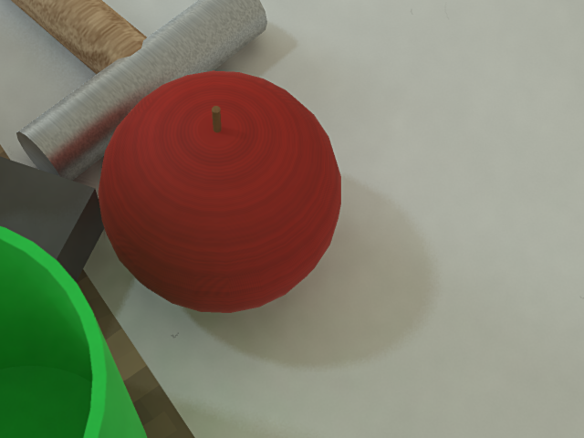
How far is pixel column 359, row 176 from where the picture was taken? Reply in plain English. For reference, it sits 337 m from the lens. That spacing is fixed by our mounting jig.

337 m can't be right. It looks like about 337 millimeters.

